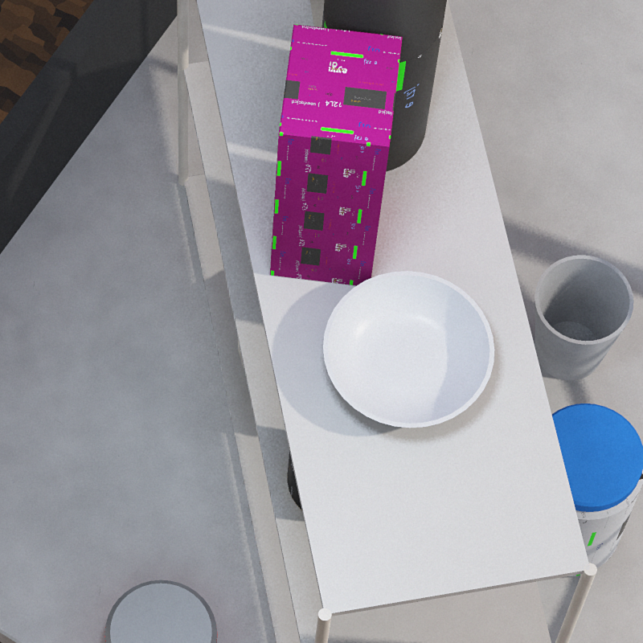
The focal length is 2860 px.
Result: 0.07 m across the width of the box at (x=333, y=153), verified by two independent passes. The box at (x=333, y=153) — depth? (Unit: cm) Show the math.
Actual size ≈ 7.0 cm (from the question)
Endpoints: (277, 149), (387, 162)
Size in pixels = √((387 − 277)² + (162 − 149)²) = 111 px
Depth = focal length × actual size / size in pixels = 2860 × 7.0 / 111 = 180.4 cm
